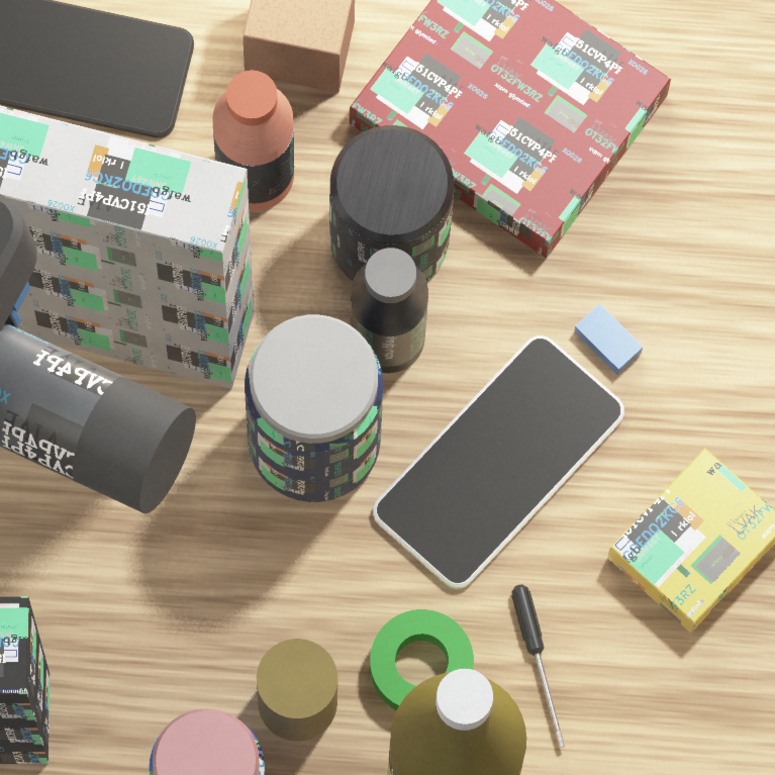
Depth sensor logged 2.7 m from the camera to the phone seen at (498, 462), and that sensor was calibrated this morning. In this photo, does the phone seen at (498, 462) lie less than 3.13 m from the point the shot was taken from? yes
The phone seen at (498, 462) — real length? about 0.15 m
